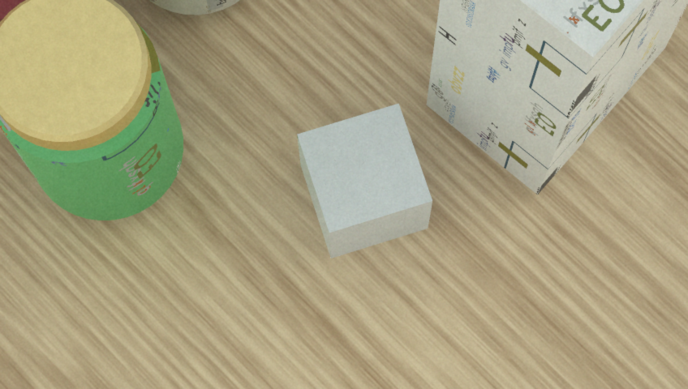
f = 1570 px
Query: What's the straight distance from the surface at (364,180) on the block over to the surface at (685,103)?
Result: 16 centimeters
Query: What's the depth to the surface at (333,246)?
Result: 67.5 centimeters
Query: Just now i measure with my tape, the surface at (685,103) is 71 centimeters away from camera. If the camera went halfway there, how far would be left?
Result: 35.5 centimeters
